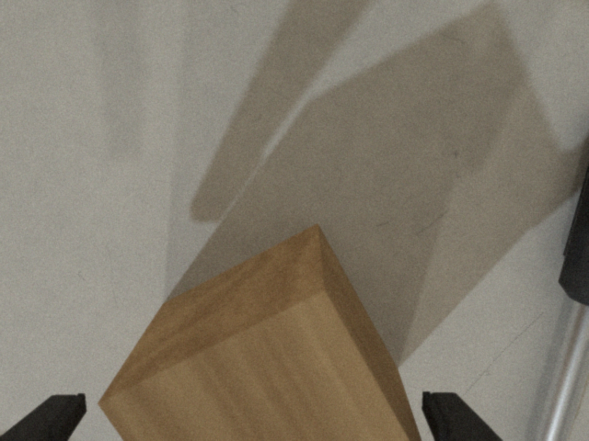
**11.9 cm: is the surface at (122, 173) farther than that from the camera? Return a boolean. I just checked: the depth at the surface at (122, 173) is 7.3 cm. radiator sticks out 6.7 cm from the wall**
False.

